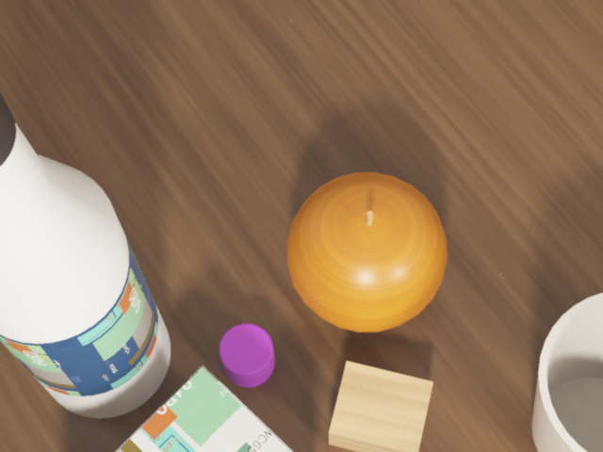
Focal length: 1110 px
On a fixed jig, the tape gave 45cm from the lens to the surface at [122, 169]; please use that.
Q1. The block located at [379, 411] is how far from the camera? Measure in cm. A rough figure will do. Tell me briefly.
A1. 39cm.

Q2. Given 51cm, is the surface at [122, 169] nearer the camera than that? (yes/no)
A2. yes

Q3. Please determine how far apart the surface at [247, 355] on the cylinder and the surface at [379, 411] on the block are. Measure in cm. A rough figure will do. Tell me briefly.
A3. It comes to 5cm.

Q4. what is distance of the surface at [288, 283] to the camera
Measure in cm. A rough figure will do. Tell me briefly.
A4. 43cm.

